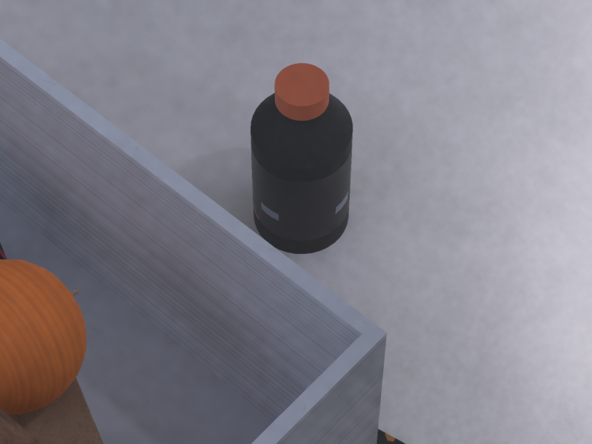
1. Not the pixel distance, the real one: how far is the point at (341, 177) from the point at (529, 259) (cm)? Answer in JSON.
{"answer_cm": 13.2}
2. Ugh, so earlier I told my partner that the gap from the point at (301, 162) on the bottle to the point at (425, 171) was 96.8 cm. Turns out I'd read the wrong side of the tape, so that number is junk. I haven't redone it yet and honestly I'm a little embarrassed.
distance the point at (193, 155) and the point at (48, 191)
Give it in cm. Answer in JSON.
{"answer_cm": 12.5}
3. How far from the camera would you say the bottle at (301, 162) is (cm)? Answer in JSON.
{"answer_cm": 94.1}
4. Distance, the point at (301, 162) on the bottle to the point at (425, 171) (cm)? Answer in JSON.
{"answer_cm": 13.3}
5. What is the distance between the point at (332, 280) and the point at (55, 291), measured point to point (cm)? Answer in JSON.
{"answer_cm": 22.5}
